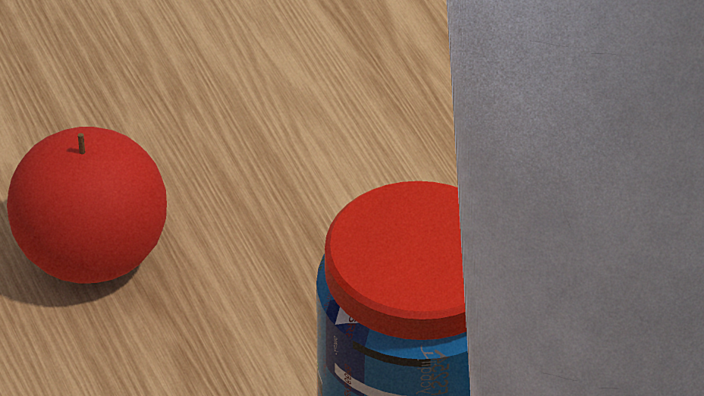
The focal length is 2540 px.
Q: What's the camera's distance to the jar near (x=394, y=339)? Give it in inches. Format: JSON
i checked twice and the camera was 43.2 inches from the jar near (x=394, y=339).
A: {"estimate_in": 43.2}
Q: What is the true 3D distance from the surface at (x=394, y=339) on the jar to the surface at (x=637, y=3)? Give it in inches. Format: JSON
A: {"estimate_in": 22.8}
